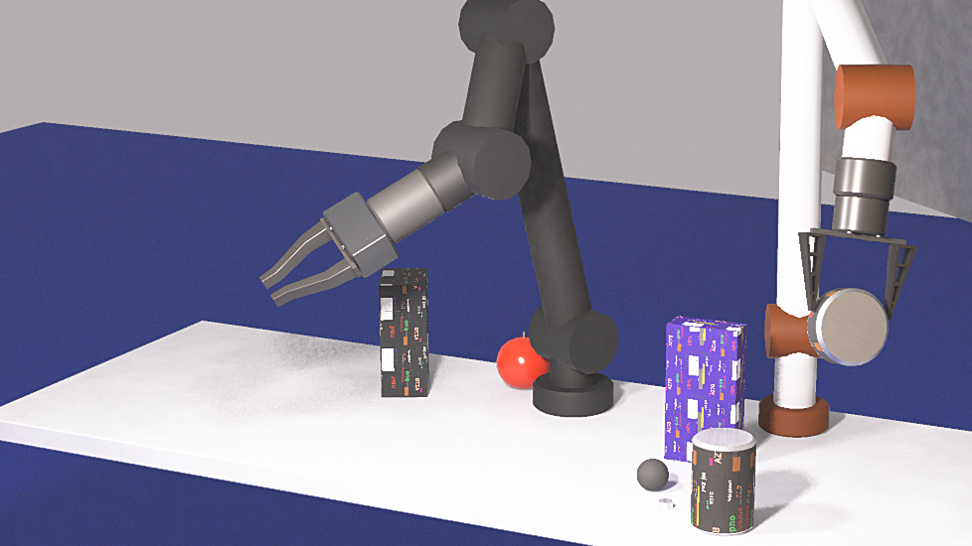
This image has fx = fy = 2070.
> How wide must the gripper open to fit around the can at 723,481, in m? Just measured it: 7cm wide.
The width of the can at 723,481 is 0.07 meters.
